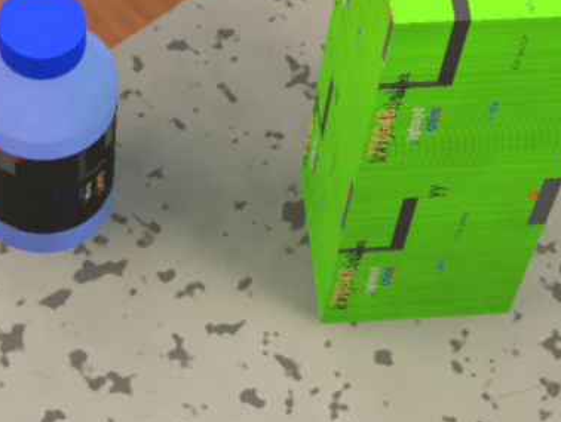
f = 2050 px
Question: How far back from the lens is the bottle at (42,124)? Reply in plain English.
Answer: Somewhere near 701 mm.

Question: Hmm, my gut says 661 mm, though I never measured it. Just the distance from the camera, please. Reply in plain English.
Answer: Maybe 701 mm.

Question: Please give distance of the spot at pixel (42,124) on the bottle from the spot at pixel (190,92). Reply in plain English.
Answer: Roughly 124 mm in a straight line.

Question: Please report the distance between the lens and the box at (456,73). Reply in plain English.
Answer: It's roughly 626 mm from the lens.

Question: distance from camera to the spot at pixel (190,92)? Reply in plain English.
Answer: Looks like 814 mm.

